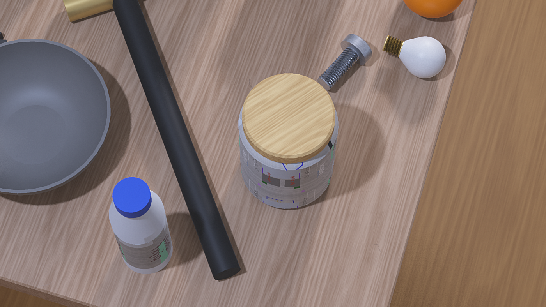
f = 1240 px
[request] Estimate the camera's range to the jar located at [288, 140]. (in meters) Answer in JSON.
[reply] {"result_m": 1.021}
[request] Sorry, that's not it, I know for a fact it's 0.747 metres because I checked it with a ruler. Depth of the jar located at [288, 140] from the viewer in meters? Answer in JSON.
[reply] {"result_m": 0.747}
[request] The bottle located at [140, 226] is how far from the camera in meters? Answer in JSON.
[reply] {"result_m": 0.732}
